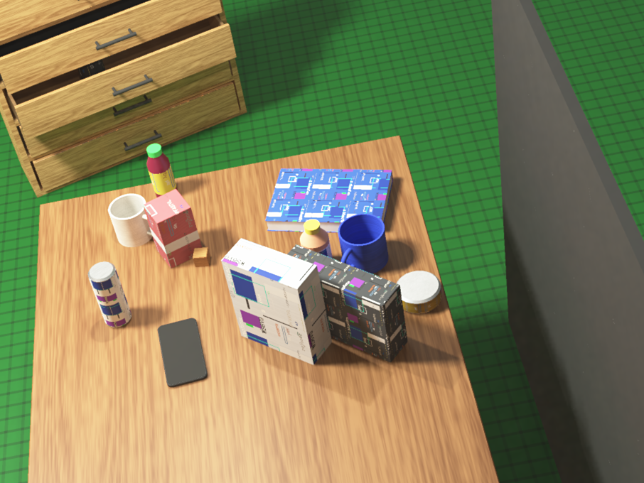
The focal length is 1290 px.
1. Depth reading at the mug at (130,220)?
Approximately 259 cm.
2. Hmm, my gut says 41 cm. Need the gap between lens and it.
Approximately 259 cm.
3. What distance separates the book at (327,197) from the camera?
Approximately 262 cm.
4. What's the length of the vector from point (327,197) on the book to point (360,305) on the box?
Approximately 43 cm.
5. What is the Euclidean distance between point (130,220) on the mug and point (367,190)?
Approximately 48 cm.
